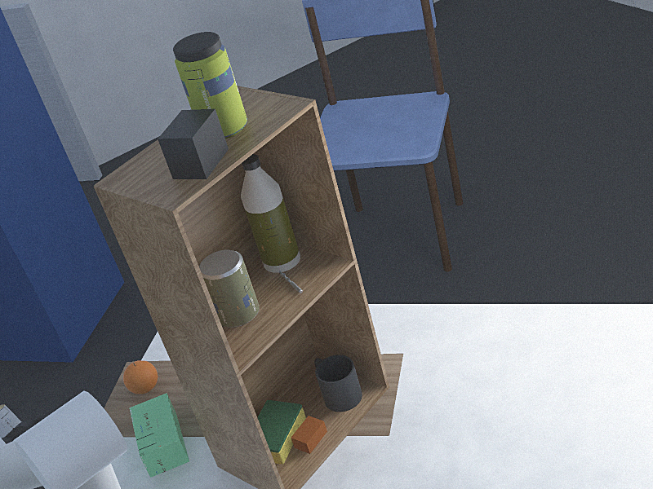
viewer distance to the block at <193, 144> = 1.26 m
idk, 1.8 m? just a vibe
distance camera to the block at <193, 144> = 1.26 m
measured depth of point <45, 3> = 3.85 m
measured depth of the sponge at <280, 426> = 1.69 m
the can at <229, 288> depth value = 1.46 m
